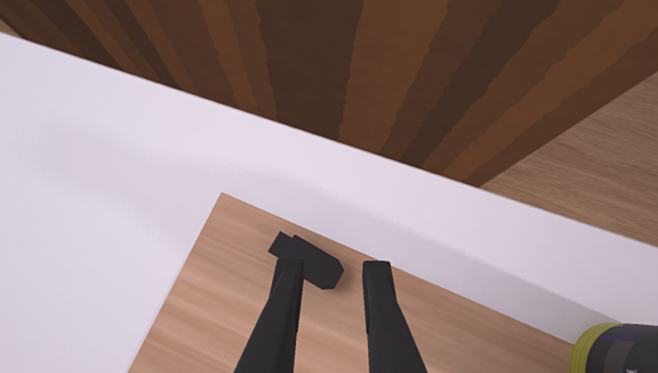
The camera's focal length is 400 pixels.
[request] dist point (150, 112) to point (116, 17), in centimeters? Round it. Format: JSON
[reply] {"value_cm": 72}
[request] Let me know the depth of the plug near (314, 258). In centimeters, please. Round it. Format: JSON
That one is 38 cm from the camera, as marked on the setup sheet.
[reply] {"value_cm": 38}
